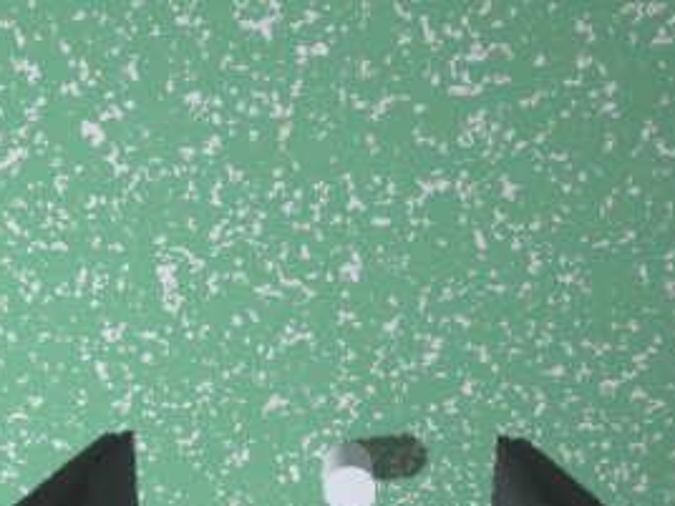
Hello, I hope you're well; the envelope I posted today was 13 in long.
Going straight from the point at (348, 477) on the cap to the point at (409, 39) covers 8.2 in.
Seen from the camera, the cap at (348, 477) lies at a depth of 11.5 in.
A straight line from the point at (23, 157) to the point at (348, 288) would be 6.7 in long.
